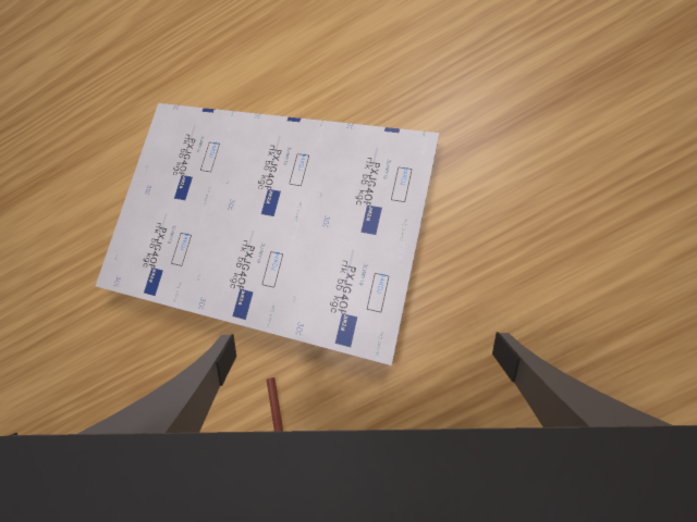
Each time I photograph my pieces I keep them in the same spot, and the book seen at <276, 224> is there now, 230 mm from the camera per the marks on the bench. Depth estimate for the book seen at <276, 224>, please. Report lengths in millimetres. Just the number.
230
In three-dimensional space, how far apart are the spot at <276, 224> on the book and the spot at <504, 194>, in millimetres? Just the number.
165
